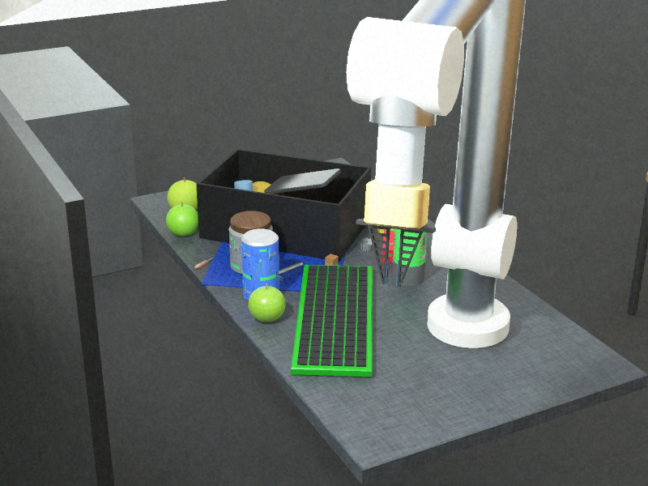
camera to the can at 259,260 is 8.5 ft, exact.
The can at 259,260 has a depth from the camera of 8.5 ft.
